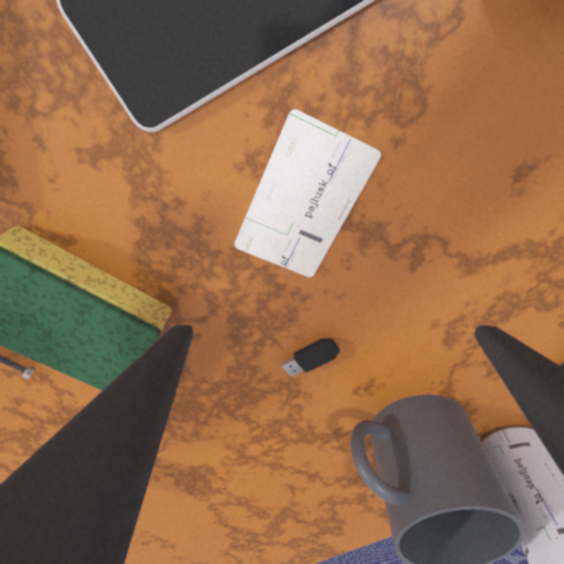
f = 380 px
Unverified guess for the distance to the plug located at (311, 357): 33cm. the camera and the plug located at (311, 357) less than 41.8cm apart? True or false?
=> true
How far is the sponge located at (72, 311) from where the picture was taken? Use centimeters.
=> approximately 22.4cm
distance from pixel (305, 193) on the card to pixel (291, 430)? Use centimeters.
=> approximately 20.6cm
